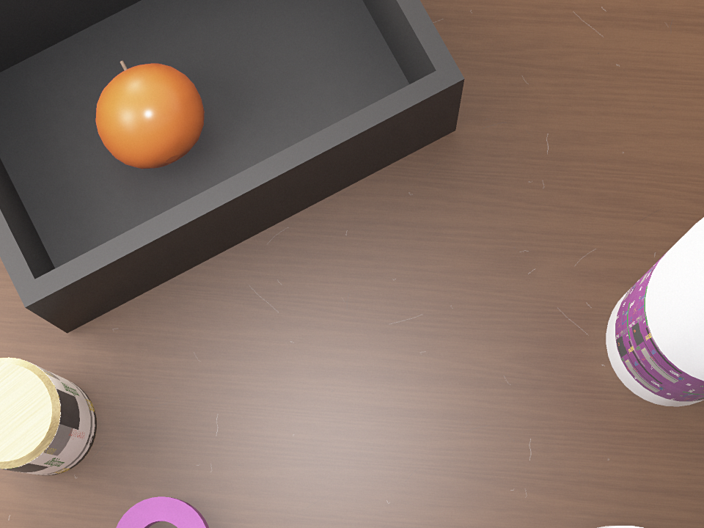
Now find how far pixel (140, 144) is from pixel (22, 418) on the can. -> ~19.9 cm
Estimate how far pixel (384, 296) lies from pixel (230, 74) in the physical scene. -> ~18.9 cm
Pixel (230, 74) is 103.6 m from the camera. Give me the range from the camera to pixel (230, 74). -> 103.6 m can't be right. It looks like about 103.6 cm.
